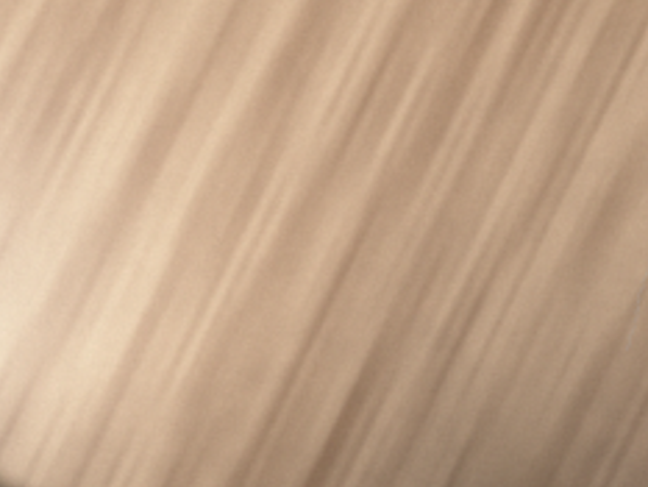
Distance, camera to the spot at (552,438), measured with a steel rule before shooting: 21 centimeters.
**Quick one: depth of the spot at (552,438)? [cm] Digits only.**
21

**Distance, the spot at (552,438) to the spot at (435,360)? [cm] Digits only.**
2.9

